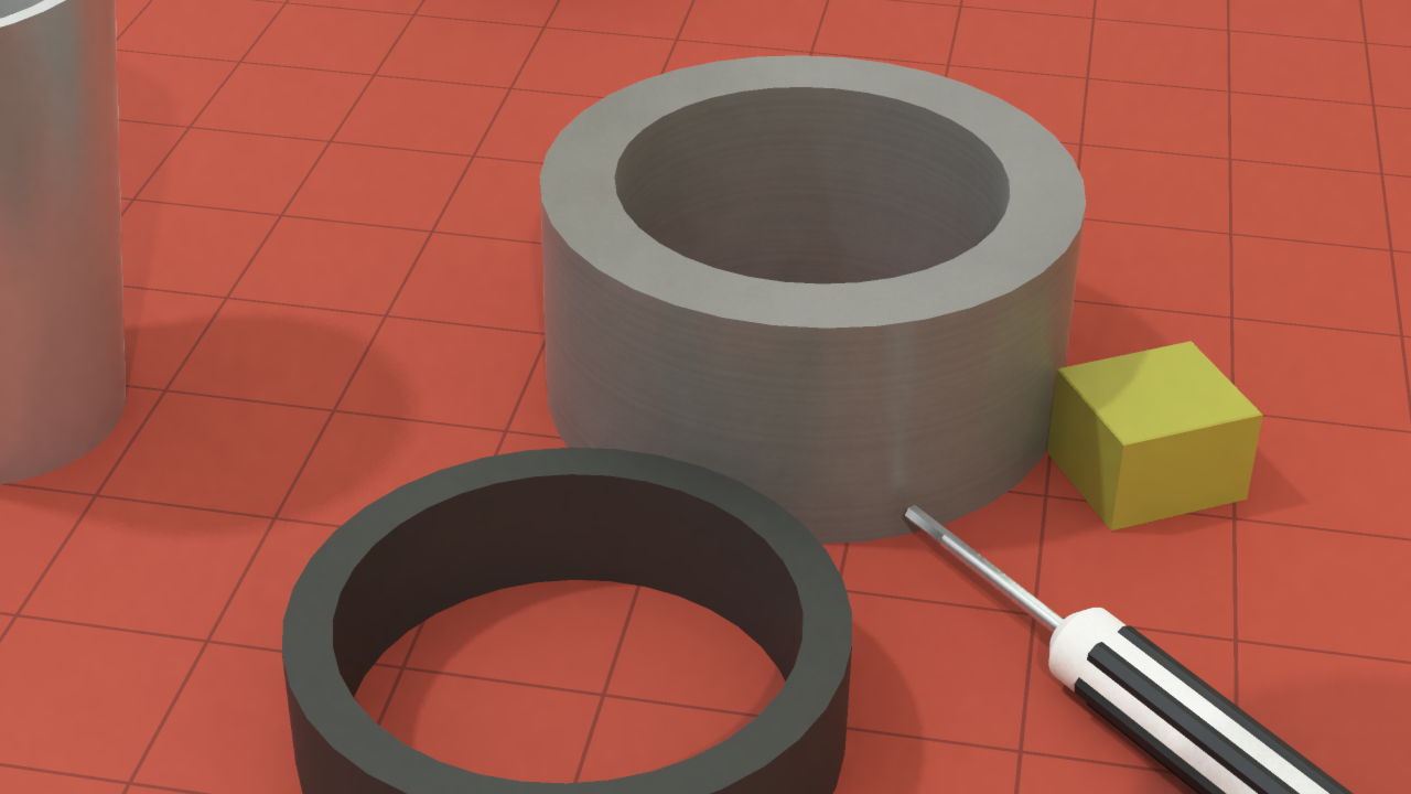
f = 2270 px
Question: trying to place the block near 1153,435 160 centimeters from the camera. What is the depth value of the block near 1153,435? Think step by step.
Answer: Actual size: about 4.1 cm
Edges: (1050, 456), (1260, 413)
Size in the image = sqrt((1260 - 1050)^2 + (456 - 413)^2) = 214 px
Distance = focal length * actual size / size in the image = 2270 * 4.1 / 214 = 43.5 cm
